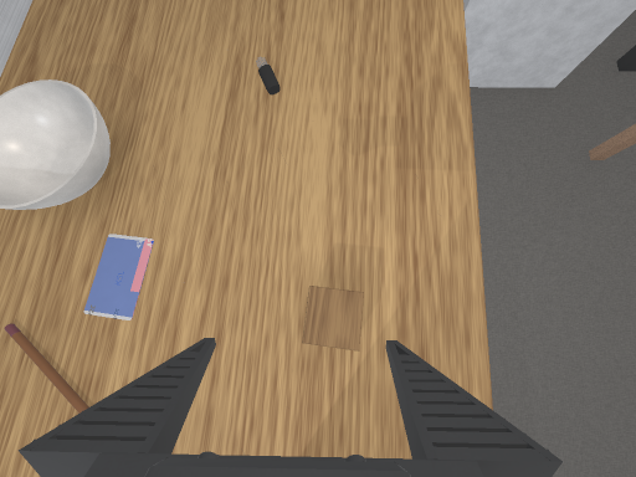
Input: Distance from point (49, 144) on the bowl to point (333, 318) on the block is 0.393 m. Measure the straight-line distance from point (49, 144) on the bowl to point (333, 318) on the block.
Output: Straight line: 0.393 m.
